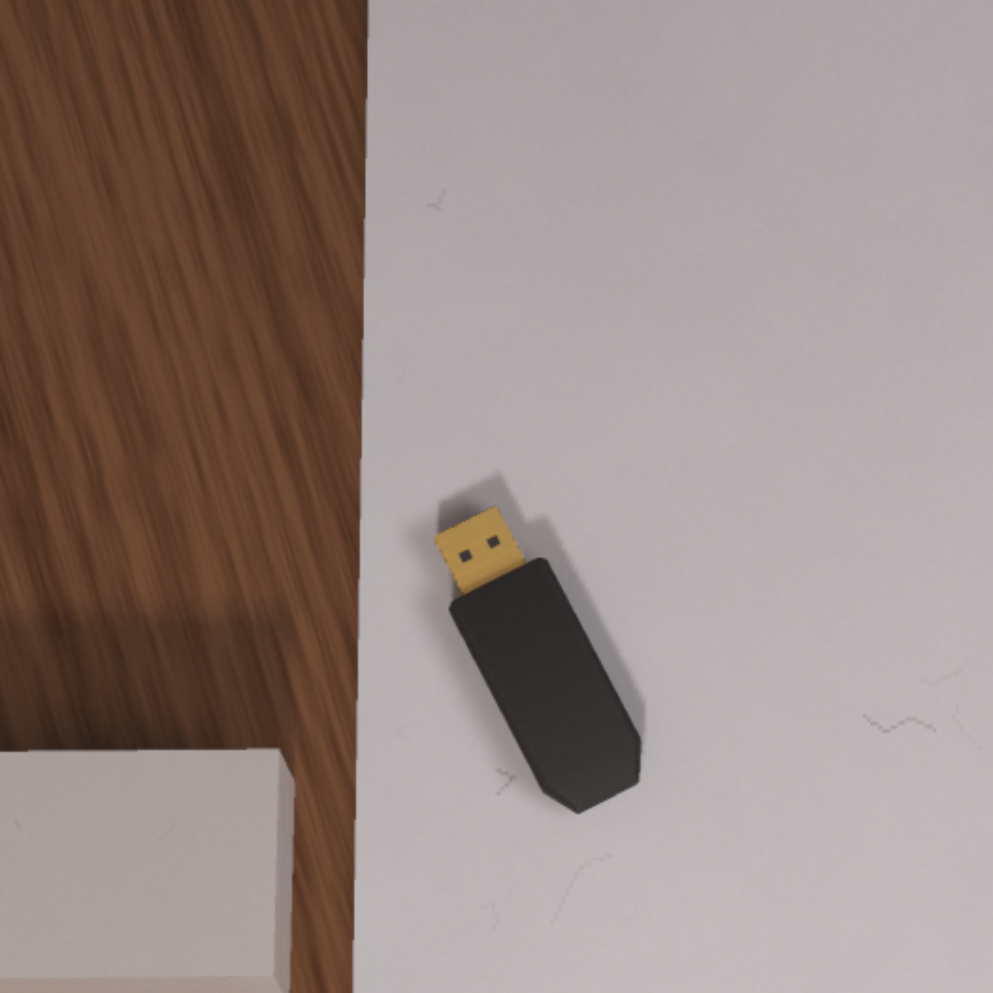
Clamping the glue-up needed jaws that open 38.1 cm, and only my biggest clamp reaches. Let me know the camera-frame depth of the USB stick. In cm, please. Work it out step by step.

Actual size ~ 1.9 cm
Opposite edges: (487, 685), (585, 634)
Size in the image = sqrt((585 - 487)**2 + (685 - 634)**2) = 110 px
Focal length ~ 6740 px
Distance = focal length * actual size / size in the image = 6740 * 1.9 / 110 = 116.4 cm
